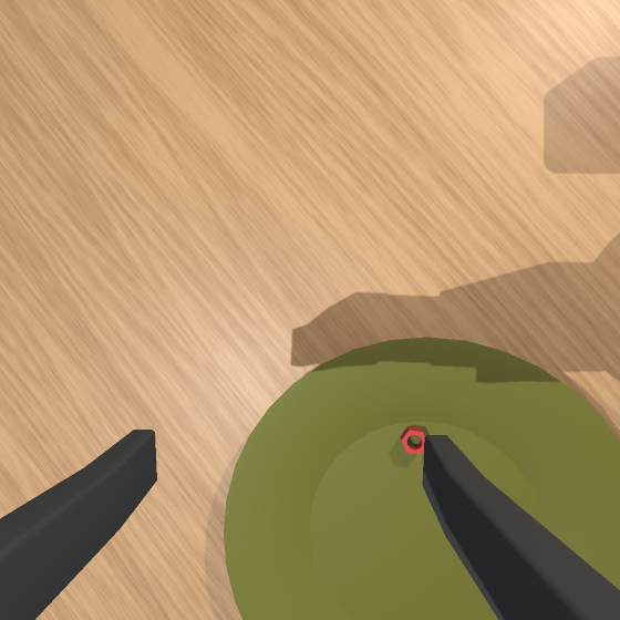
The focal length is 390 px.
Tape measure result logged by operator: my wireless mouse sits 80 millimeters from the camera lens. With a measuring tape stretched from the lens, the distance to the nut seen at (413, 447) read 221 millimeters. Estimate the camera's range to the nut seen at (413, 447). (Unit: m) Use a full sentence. The nut seen at (413, 447) sits 0.221 meters from the camera.
